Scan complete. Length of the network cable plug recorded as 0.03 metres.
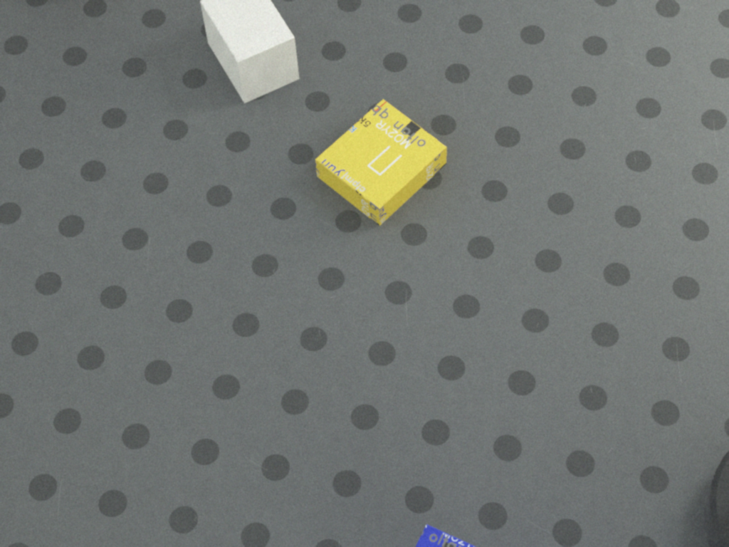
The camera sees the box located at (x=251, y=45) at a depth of 1.289 metres.
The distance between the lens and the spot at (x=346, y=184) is 1.258 metres.
